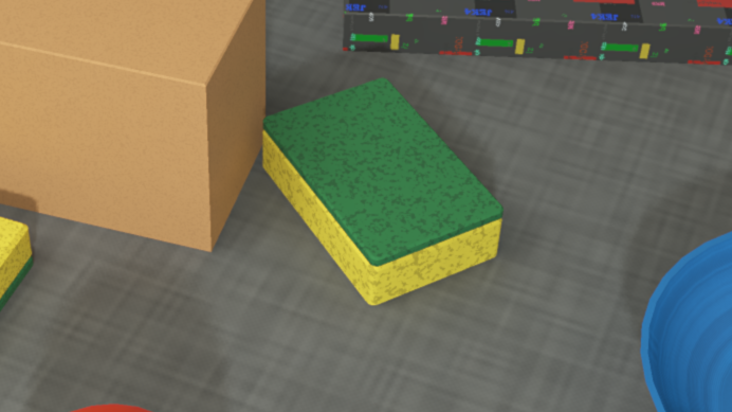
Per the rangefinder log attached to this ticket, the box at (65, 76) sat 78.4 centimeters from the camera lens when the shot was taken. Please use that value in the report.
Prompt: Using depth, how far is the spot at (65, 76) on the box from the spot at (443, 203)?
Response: 21.6 centimeters.

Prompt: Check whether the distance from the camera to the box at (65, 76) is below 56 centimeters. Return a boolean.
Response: False

